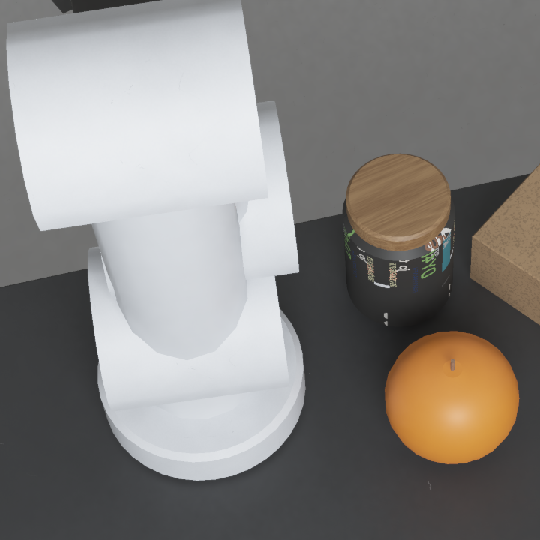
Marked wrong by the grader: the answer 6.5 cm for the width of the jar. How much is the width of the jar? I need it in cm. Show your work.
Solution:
Depth ≈ 118.9 cm
Endpoints: (344, 240), (453, 240)
Size in the image = 453 − 344 = 109 px
Focal length ≈ 1940 px
Real size = depth × size in the image / focal length = 118.9 × 109 / 1940 = 6.7 cm
